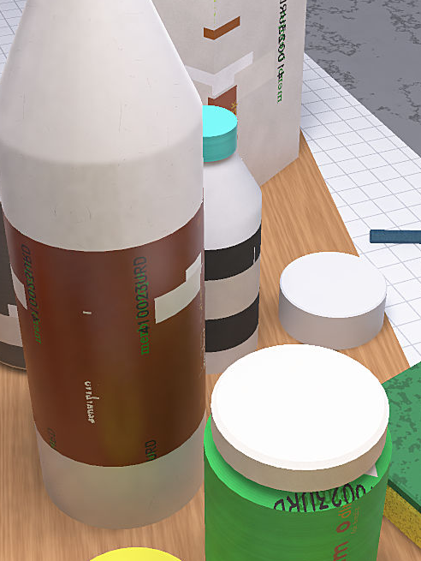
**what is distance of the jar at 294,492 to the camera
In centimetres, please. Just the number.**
35.7

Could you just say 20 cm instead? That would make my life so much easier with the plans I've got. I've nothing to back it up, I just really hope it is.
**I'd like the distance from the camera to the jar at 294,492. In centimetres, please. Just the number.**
35.7

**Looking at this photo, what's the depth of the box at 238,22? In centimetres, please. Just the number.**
58.7

